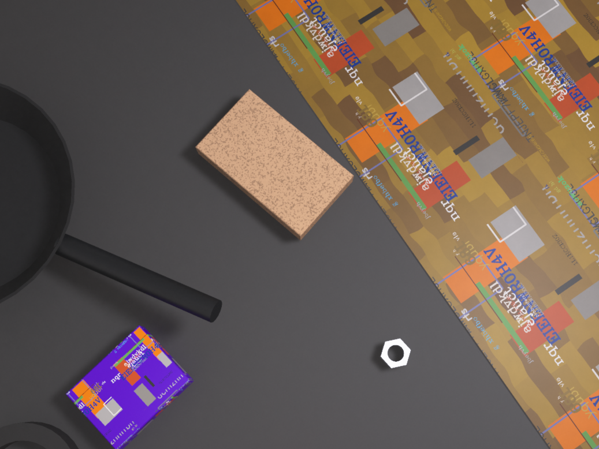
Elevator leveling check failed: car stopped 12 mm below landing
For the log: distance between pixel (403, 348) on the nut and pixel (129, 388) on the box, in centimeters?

26.3 cm

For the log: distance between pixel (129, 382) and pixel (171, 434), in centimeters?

6.6 cm

